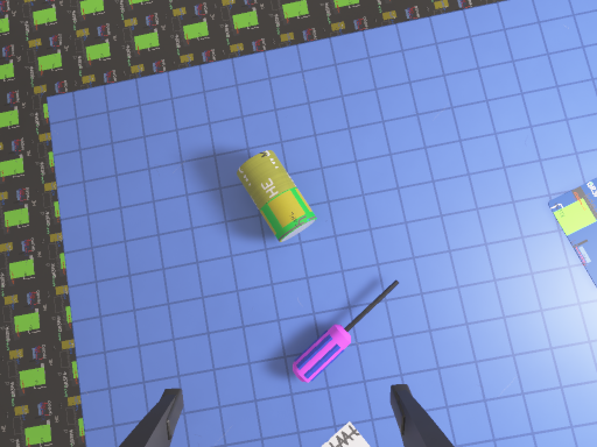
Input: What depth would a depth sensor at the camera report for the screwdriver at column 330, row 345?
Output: The camera is 0.272 m from the screwdriver at column 330, row 345.
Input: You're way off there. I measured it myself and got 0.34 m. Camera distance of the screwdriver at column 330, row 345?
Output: 0.34 m from the camera.
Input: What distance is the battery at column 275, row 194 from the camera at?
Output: That's 0.339 m.
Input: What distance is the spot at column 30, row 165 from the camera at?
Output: The camera is 1.593 m from the spot at column 30, row 165.
